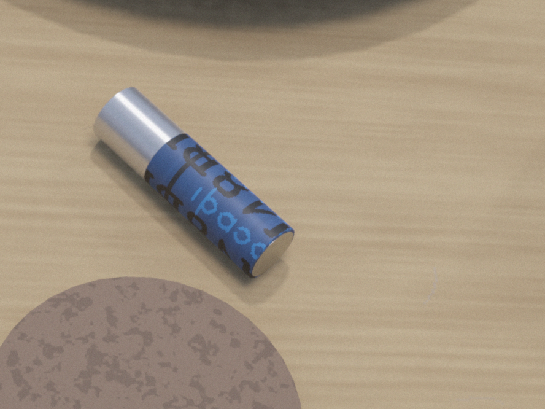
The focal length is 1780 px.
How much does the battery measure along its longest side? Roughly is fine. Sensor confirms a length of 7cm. 7cm
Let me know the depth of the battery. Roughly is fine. about 53cm
